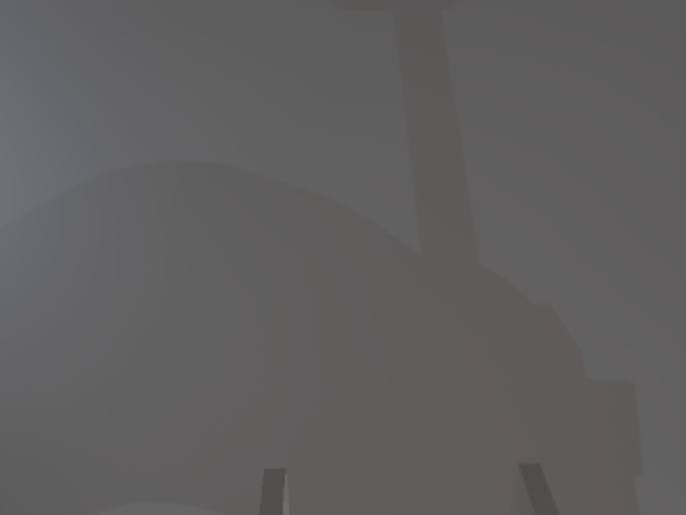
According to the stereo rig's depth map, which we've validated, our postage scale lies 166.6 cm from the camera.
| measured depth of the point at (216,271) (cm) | 18.4 |
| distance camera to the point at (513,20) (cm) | 20.8 |
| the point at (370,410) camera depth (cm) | 16.7 |
